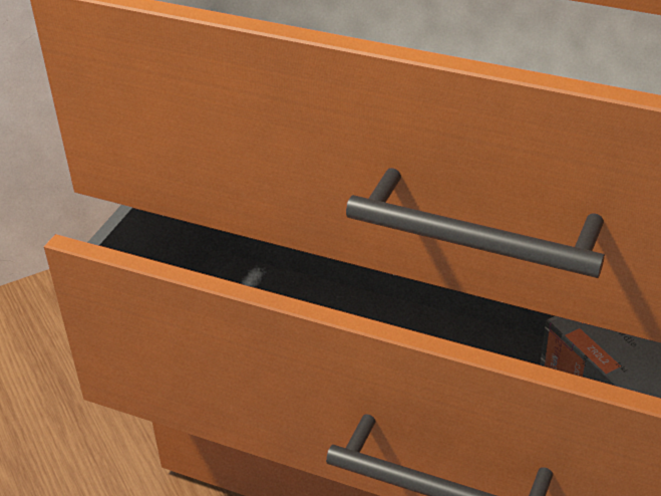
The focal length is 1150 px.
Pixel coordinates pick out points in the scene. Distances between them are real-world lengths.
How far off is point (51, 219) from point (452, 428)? ~54.1 cm
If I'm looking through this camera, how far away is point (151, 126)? ~59.9 cm
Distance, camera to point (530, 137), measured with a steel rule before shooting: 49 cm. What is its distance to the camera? 49 cm
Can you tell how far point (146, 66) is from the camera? ~55.4 cm
